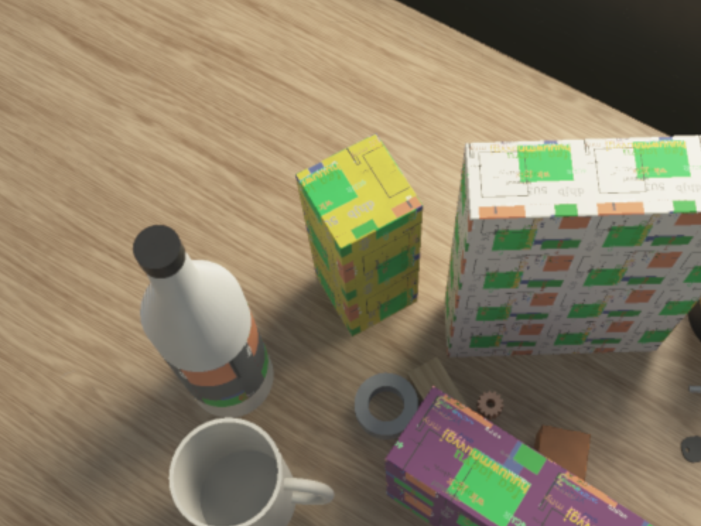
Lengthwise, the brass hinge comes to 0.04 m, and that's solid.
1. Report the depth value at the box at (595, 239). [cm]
Roughly 64.8 cm.
